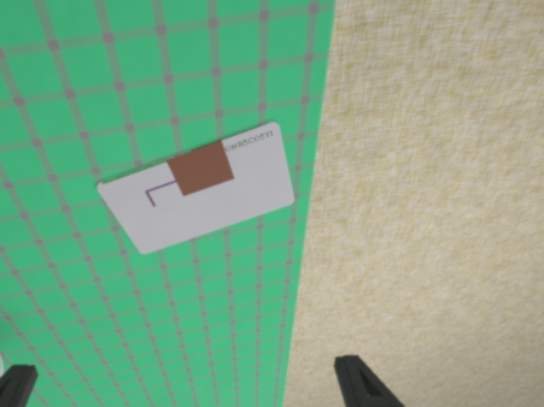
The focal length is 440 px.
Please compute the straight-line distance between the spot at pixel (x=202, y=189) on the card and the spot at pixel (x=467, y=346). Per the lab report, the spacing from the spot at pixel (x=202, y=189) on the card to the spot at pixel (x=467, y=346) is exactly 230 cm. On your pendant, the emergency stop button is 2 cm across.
It comes to 230 cm.

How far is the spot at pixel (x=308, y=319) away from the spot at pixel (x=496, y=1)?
It comes to 108.6 cm.

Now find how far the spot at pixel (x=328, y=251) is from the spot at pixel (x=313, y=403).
It comes to 122.8 cm.

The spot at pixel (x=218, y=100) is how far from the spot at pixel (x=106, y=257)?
8.6 cm

